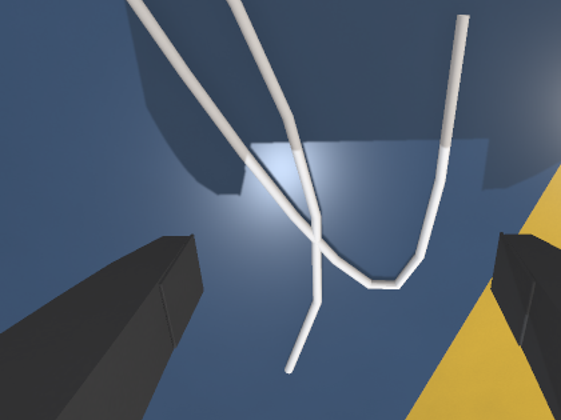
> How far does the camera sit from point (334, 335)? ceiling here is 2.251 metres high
0.157 metres
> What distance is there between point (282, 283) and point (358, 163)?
0.054 metres
